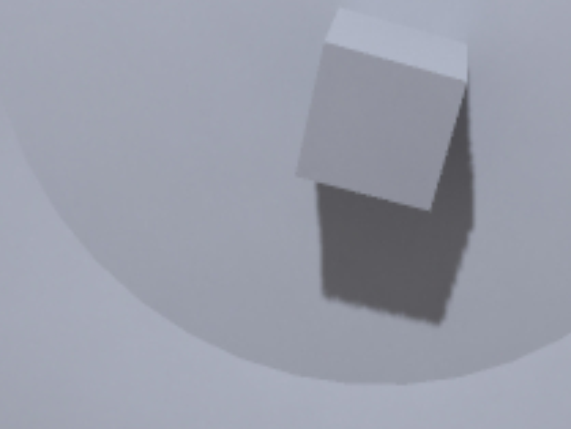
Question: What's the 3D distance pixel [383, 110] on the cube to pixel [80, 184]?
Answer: 72 millimeters.

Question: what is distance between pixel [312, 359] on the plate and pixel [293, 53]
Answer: 68 millimeters.

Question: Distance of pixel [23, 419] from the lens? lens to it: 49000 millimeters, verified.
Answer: I think there's been a mix-up: it looks like 234 millimeters, not 49000 millimeters.

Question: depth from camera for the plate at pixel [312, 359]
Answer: 230 millimeters.

